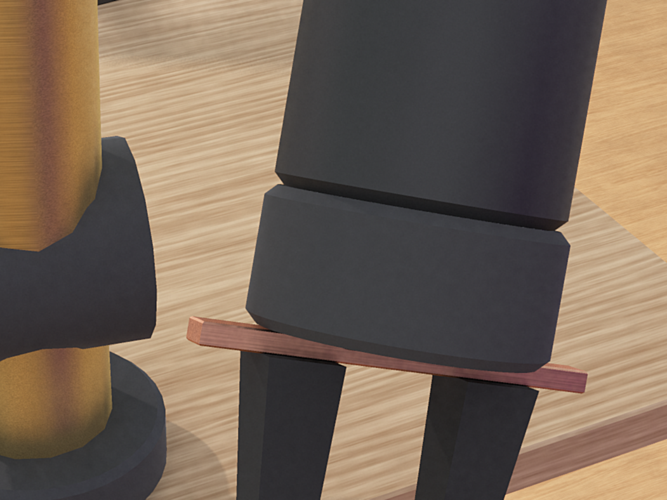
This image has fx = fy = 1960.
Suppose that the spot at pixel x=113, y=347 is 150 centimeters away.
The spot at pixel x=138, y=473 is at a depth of 132.4 centimeters.
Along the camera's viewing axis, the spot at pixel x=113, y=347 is 150 centimeters out.
